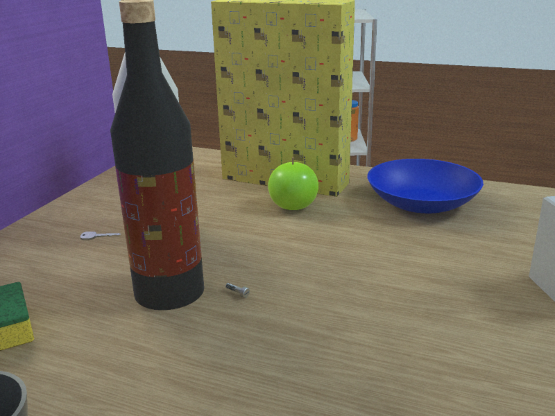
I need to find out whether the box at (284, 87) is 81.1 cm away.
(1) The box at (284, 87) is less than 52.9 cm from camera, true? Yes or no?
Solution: No.
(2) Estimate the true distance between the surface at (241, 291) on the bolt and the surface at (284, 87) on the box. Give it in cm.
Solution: I get 33.5 cm.
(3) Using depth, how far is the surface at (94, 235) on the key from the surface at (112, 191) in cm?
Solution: I'd say 15.2 cm.
